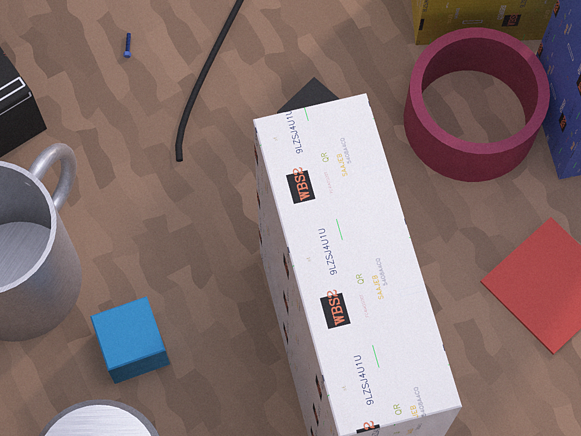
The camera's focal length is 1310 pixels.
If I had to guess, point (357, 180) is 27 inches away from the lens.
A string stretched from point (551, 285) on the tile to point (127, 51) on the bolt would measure 13 inches.
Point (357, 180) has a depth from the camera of 26 inches.
